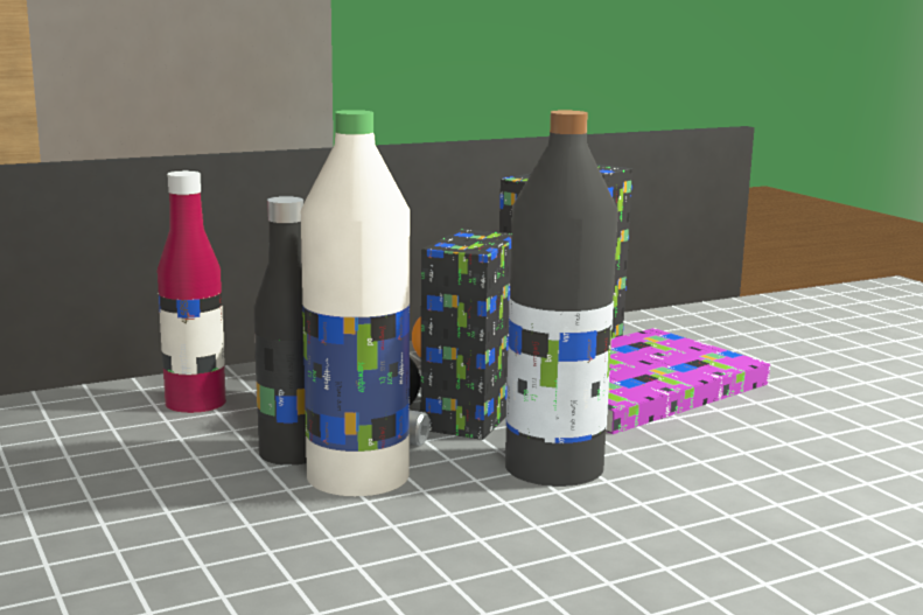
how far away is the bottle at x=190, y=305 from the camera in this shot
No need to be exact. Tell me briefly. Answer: The bottle at x=190, y=305 sits about 1.15 metres away.
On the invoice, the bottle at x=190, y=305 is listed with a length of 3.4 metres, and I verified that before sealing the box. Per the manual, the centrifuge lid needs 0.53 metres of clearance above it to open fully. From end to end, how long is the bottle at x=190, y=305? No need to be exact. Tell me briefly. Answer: Roughly 0.24 metres. The 3.4 metres figure must have the wrong number or unit.
